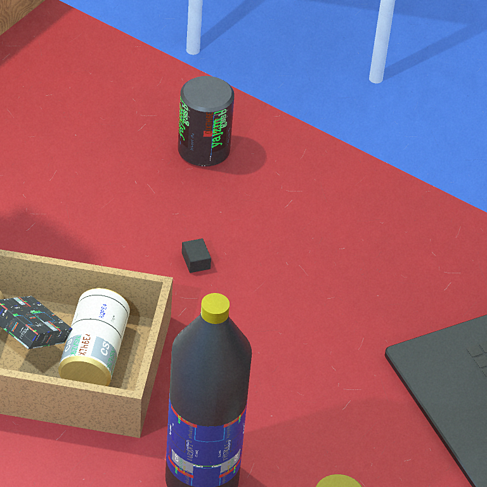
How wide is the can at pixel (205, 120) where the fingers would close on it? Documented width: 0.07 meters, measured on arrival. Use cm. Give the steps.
True size = 7.0 cm (as stated)
So the width is 7.0 cm.
